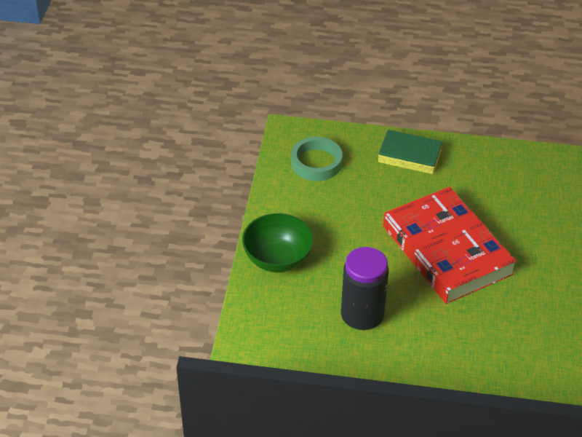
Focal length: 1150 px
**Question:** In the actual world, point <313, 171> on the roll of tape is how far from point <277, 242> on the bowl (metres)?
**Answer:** 0.17 meters.

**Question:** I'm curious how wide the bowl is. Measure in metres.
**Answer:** 0.12 meters.

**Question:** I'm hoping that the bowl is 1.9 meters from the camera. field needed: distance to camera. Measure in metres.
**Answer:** 2.04 meters.

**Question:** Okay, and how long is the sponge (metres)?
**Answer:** 0.11 meters.

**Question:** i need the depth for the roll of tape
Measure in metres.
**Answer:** 2.14 meters.

